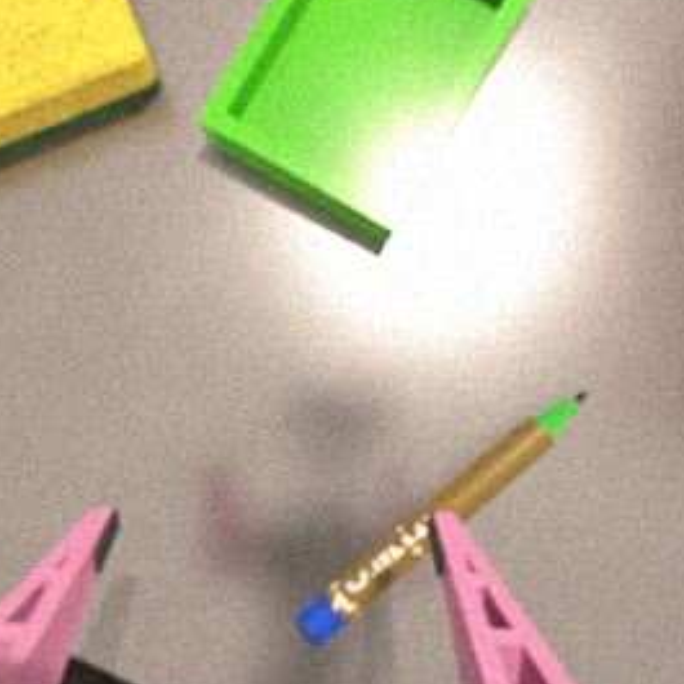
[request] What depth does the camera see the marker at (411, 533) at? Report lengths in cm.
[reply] approx. 22.5 centimeters
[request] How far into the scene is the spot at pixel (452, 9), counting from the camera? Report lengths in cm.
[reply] approx. 24.8 centimeters
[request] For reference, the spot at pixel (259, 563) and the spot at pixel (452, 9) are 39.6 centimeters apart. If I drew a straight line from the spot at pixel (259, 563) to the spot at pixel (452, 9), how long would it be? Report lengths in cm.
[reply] 39.6 centimeters
